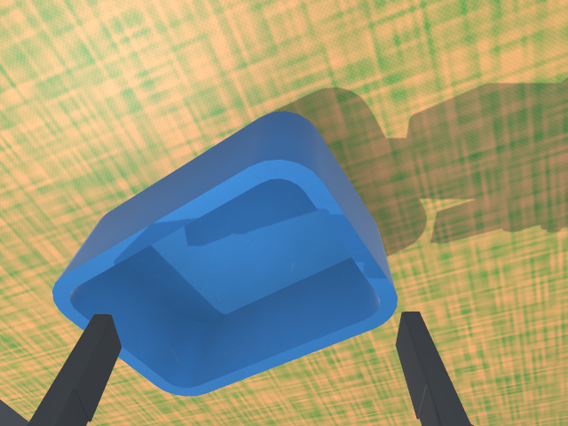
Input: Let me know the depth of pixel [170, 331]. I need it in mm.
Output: Around 182 mm.
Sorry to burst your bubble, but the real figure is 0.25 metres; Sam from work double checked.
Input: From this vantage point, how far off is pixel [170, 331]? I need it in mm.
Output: 250 mm.
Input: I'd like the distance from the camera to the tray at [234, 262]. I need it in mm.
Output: Around 242 mm.
